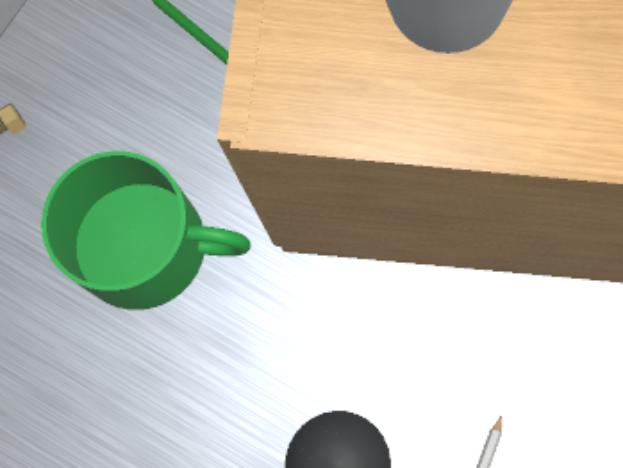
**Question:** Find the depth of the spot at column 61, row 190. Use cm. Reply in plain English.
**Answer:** The spot at column 61, row 190 sits 85.2 cm from the camera.

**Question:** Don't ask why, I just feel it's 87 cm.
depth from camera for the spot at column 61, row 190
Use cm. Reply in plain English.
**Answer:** The scene depth at the spot at column 61, row 190 is 85.2 cm.

